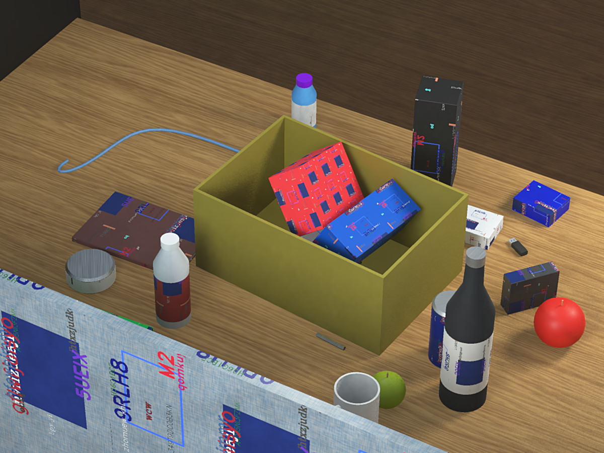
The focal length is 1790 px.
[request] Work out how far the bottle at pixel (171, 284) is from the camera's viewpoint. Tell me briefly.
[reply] The camera sees the bottle at pixel (171, 284) at a depth of 2.9 m.
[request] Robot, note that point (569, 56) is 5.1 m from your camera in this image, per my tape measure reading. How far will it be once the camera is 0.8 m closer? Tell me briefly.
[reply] It works out to 4.3 m.
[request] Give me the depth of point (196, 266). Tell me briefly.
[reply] The z-distance from the camera to point (196, 266) is 3.1 m.
